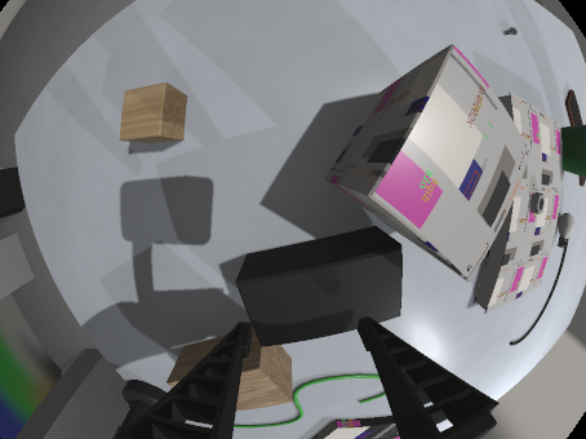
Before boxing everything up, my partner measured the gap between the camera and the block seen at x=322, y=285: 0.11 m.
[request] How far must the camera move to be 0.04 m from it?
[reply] That would be 0.07 m.
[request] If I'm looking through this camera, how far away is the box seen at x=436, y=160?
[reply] It's 0.06 m away.
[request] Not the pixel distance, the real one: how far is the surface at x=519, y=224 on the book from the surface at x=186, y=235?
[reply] 0.29 m
